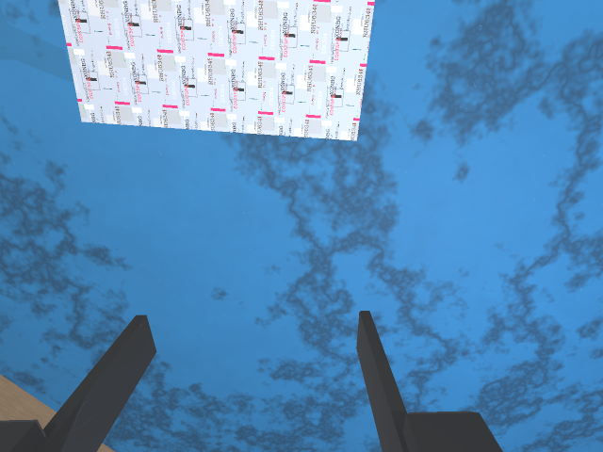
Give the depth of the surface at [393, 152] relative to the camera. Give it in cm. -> 30 centimetres.
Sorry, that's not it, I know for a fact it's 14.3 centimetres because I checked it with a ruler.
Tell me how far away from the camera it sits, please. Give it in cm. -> 14.3 centimetres.
